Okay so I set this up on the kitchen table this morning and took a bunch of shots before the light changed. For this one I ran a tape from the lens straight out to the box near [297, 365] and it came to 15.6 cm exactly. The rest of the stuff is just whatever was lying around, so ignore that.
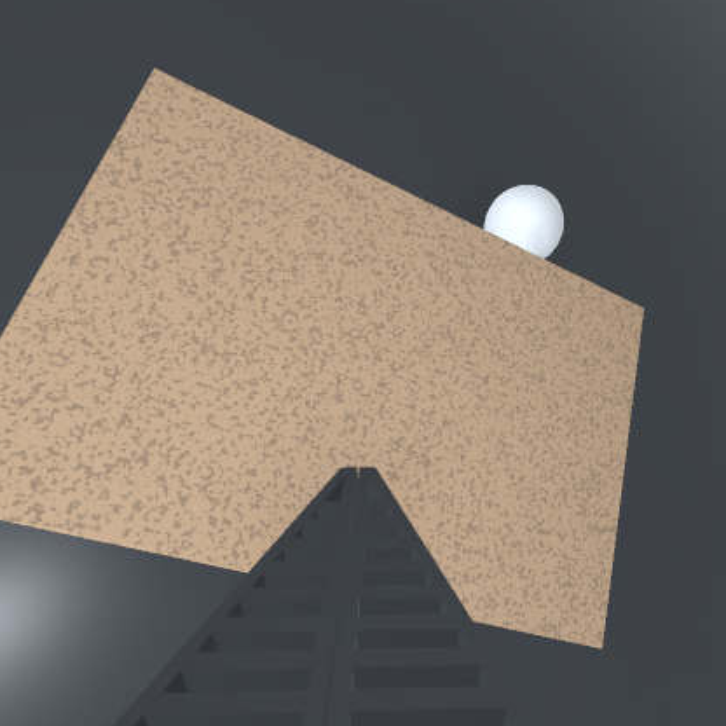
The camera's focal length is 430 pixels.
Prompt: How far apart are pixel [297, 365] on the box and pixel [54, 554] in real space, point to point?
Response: around 14.1 cm

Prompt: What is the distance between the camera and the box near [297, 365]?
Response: 15.6 cm

